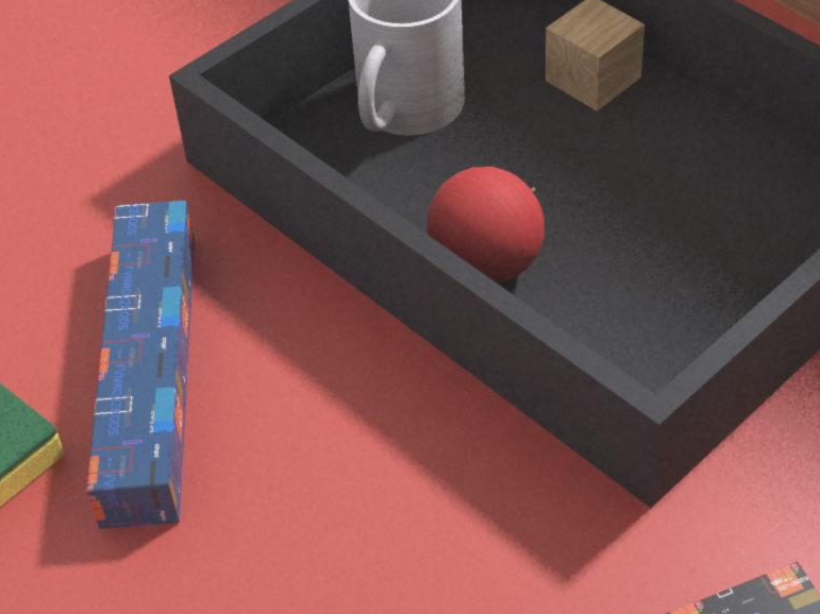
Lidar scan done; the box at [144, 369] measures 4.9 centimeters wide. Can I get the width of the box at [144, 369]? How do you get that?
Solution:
Actual span = 4.9 cm, as given
There's nothing to calculate: the width is 4.9 cm.
